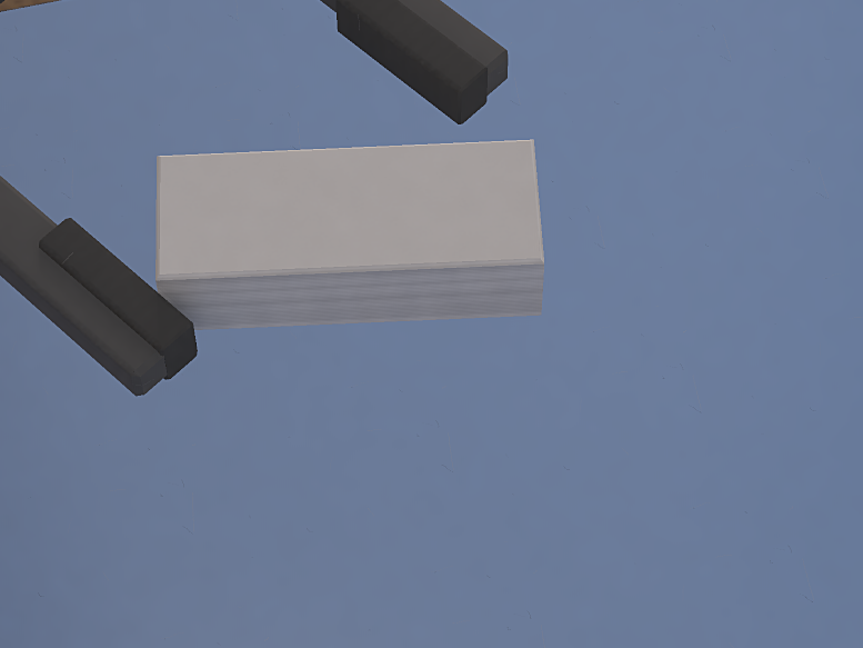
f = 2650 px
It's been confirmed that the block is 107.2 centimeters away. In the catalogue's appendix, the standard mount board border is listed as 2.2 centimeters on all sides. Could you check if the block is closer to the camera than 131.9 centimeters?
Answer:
Yes
